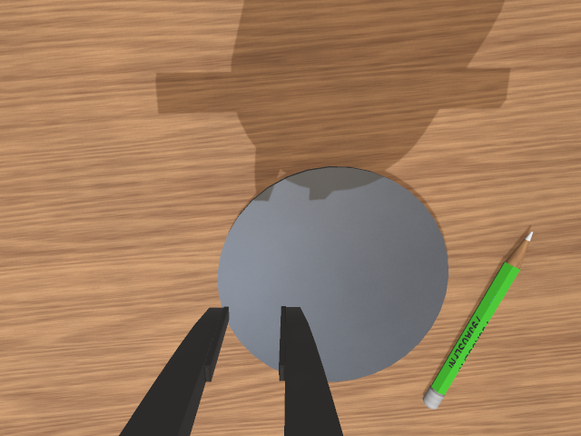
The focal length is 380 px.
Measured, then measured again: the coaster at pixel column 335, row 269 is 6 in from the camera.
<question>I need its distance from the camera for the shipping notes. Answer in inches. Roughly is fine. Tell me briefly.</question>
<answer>Using the given value, 6 in.</answer>
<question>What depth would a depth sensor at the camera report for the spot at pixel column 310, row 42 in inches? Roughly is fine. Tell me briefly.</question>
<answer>The camera is 5 in from the spot at pixel column 310, row 42.</answer>
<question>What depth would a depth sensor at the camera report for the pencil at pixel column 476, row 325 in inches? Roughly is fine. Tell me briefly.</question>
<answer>6 in from the camera.</answer>
